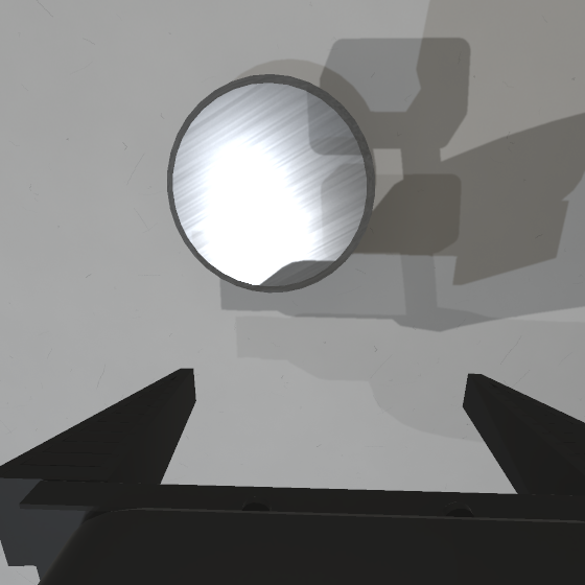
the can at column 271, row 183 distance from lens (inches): 5.3
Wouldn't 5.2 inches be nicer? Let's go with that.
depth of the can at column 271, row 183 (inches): 5.3
